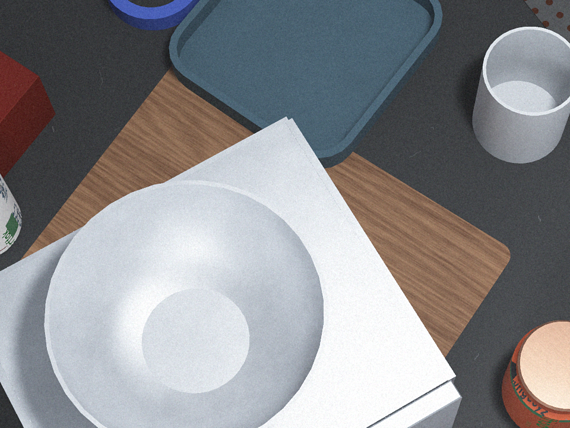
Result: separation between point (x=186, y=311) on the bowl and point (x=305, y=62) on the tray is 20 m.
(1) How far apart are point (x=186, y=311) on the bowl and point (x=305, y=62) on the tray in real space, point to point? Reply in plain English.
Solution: About 19.7 inches, going by the photo. Is 20 m a typo?
